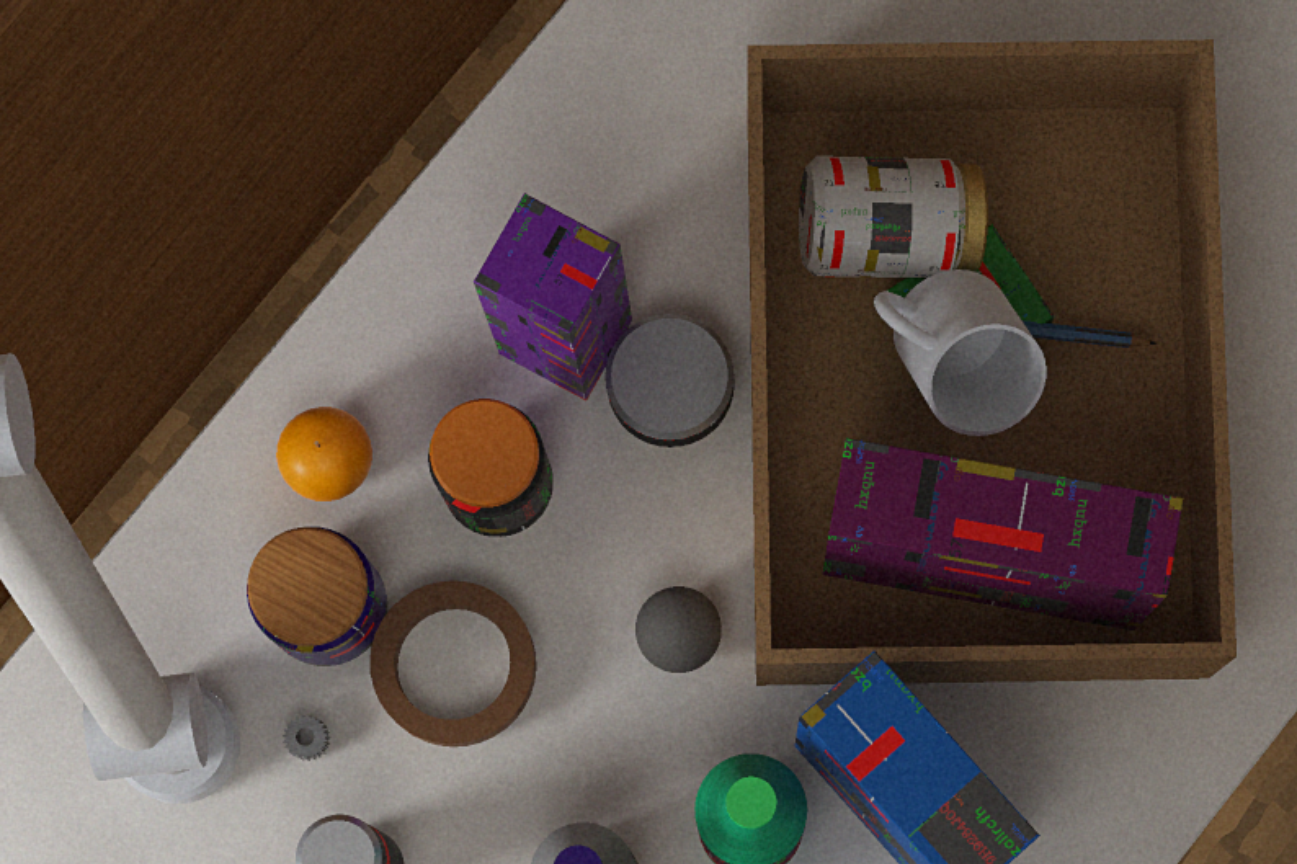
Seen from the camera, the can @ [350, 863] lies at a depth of 190 centimetres.
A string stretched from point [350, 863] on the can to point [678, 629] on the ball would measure 26 centimetres.
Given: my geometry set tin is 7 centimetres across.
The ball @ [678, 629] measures 5 centimetres across.
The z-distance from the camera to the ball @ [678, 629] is 200 centimetres.
